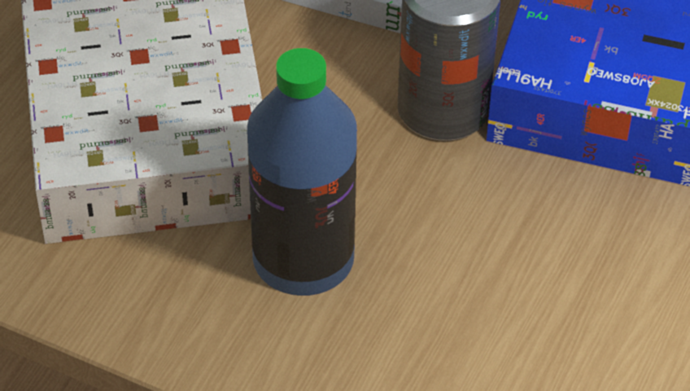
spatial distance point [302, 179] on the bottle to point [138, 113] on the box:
168 mm
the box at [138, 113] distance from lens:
1286 mm
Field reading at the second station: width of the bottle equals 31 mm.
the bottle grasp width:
31 mm
